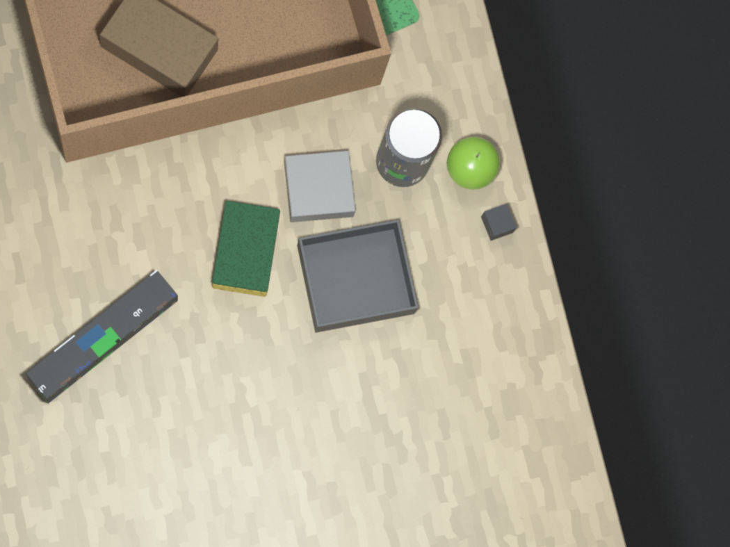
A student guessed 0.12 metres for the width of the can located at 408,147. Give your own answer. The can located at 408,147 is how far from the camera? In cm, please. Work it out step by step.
Actual size ≈ 6.3 cm
Opposite edges: (384, 135), (432, 159)
Size in pixels = √((432 − 384)² + (159 − 135)²) = 54 px
Focal length ≈ 1930 px
Depth = focal length × actual size ÷ size in pixels = 1930 × 6.3 ÷ 54 = 225.2 cm
